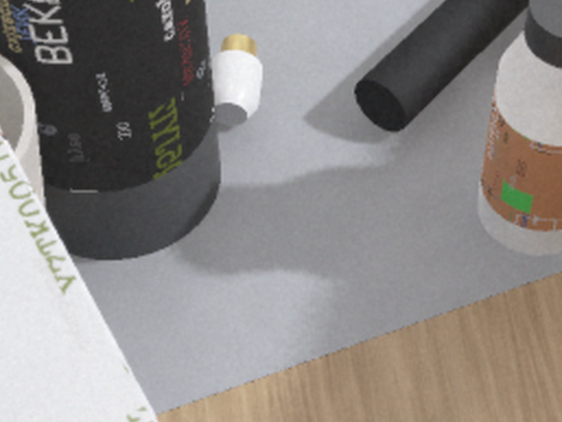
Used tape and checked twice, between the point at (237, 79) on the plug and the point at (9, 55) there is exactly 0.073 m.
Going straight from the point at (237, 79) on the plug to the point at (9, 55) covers 0.073 m.
